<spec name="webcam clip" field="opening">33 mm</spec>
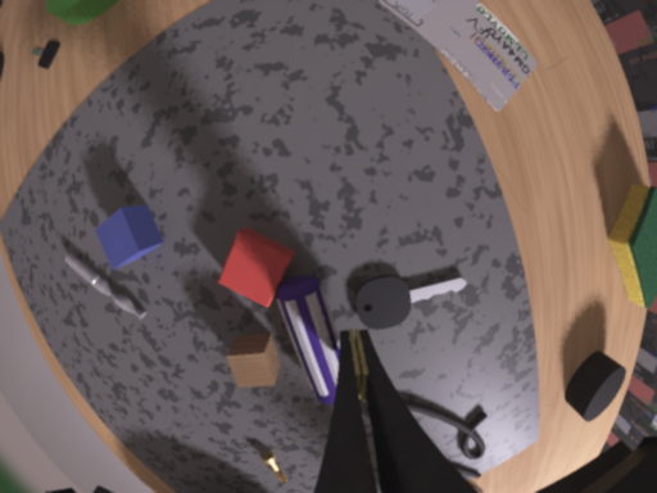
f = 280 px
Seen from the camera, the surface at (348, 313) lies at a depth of 135 mm.
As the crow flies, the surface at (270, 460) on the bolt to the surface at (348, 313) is 122 mm.
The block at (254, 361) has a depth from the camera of 119 mm.
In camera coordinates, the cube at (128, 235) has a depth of 104 mm.
